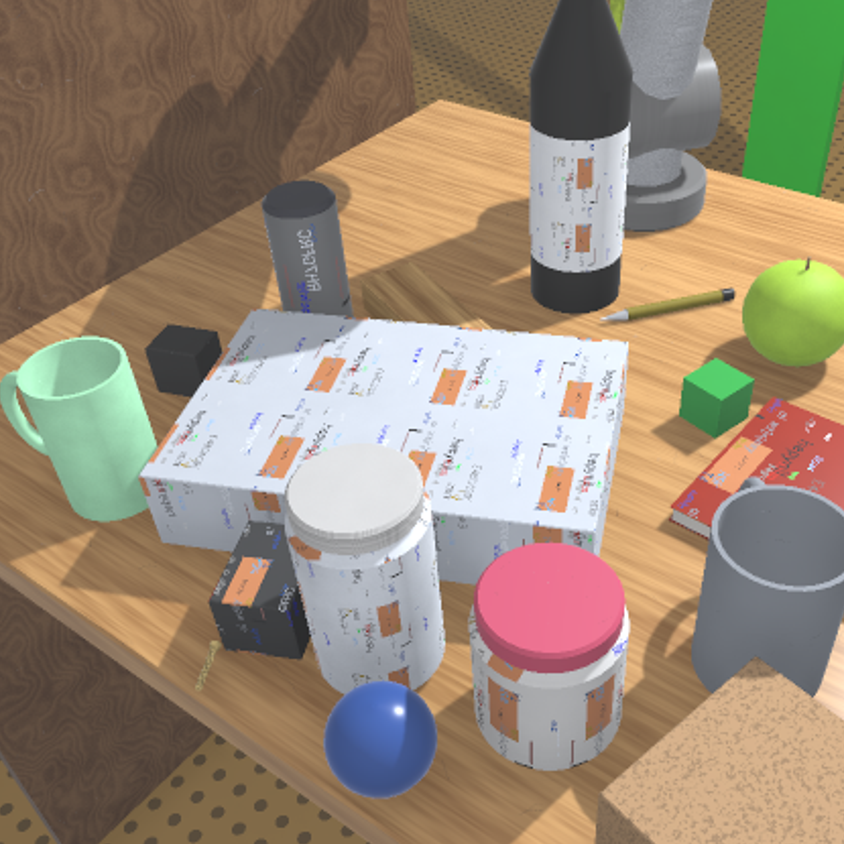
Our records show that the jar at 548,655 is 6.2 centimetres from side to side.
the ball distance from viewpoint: 40.3 centimetres
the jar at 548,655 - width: 6.2 centimetres
